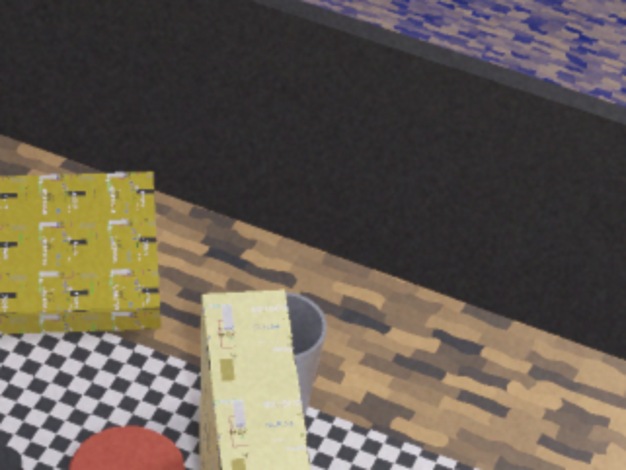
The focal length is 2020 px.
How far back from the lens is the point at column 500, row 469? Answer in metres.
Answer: 1.5 meters
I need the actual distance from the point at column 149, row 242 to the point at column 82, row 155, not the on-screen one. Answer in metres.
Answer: 0.3 meters
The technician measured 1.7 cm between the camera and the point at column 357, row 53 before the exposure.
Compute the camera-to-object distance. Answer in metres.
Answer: Roughly 1.7 meters. The 1.7 cm figure must have the wrong number or unit.
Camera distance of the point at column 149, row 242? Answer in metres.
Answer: 1.6 meters
